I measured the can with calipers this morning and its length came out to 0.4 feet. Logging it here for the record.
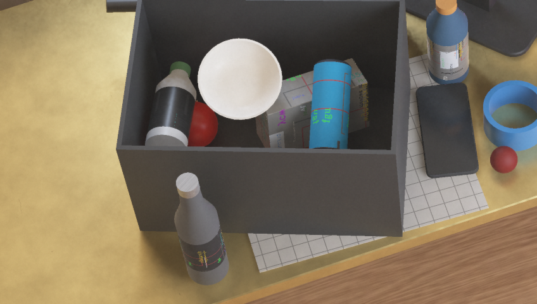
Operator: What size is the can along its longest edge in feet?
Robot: 0.4 feet.
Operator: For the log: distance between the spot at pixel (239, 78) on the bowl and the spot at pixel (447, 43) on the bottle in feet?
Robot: 1 foot.
